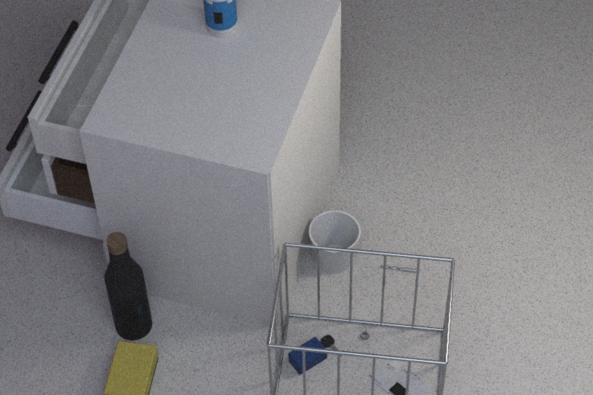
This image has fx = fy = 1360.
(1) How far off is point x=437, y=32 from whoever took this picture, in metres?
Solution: 2.59
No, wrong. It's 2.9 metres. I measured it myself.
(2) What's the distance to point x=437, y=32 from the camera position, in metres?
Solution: 2.9
